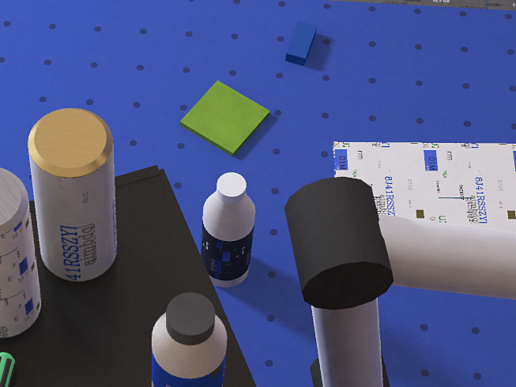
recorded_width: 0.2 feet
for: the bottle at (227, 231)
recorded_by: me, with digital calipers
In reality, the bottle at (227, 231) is 0.2 feet wide.
